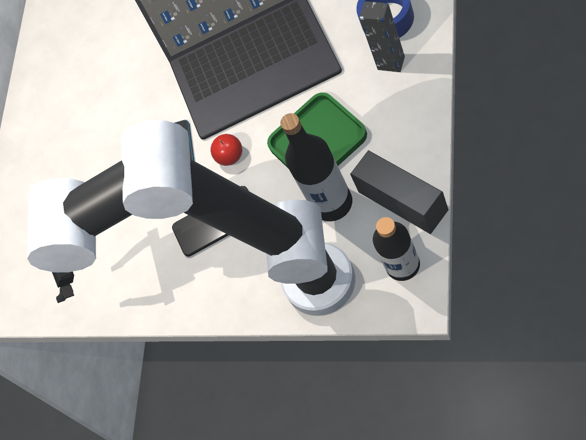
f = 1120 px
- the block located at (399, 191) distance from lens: 192 cm.
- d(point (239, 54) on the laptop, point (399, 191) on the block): 49 cm.
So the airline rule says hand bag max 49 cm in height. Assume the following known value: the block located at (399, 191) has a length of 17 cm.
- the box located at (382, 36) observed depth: 198 cm.
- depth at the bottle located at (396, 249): 180 cm.
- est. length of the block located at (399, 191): 17 cm.
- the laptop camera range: 219 cm.
